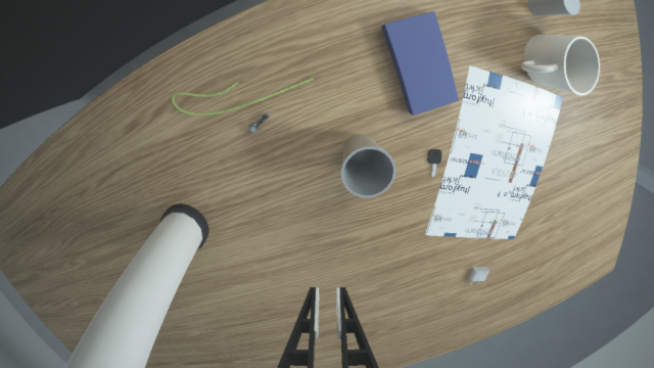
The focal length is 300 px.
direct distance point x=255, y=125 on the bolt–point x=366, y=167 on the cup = 169 millimeters
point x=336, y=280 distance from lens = 550 millimeters
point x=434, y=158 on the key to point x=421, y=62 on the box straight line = 153 millimeters
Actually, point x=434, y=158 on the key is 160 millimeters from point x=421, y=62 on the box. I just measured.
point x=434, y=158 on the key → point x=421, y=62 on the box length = 160 millimeters
